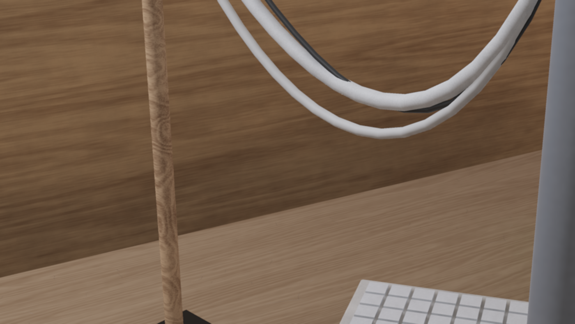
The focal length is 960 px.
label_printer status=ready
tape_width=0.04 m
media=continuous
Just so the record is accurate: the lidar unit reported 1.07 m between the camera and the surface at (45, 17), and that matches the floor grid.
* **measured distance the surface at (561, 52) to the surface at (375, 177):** 0.89 m.
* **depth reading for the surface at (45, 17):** 1.07 m.
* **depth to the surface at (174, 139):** 1.19 m.
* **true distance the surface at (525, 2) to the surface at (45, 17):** 0.7 m.
